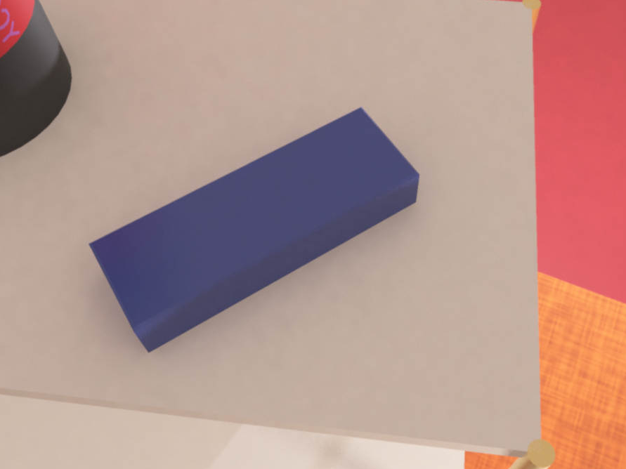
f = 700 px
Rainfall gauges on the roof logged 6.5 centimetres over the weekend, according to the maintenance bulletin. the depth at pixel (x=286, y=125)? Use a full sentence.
Pixel (x=286, y=125) has a depth from the camera of 27.6 centimetres.
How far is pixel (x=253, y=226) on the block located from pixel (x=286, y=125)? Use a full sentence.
Measured in 3D, the distance from pixel (x=253, y=226) on the block to pixel (x=286, y=125) is 6.2 centimetres.
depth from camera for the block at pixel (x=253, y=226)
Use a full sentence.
The camera depth at the block at pixel (x=253, y=226) is 23 centimetres.
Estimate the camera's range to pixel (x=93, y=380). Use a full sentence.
Pixel (x=93, y=380) has a depth from the camera of 22.7 centimetres.
